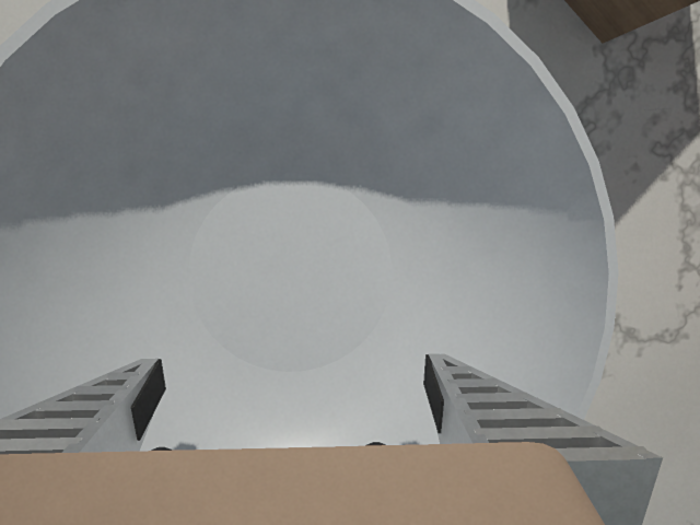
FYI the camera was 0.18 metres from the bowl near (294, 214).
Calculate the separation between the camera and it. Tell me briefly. Based on your figure, 0.18 metres.
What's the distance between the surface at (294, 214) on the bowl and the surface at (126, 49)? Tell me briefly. It comes to 0.074 metres.
